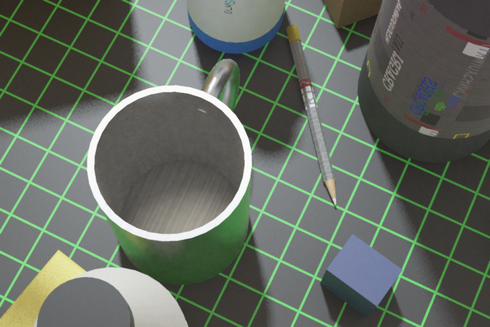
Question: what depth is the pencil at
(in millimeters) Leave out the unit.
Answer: 508

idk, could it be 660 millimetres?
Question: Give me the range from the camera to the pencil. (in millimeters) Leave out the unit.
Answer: 508

